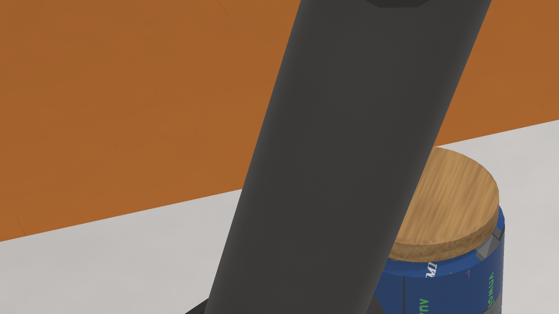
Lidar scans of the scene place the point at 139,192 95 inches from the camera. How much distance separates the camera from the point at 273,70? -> 101.2 inches
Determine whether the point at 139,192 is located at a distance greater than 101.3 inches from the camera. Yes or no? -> No
